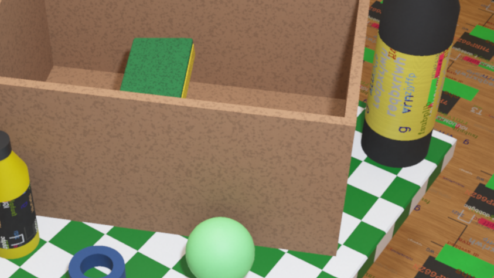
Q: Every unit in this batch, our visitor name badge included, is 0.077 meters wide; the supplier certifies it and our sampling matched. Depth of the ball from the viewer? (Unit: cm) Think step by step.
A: Physical span: about 6.5 cm
Edges: (195, 276), (244, 227)
Apparent span = sqrt((244 - 195)^2 + (276 - 227)^2) = 69 px
Focal length: about 950 px
Depth = focal length * physical span / apparent span = 950 * 6.5 / 69 = 89.5 cm
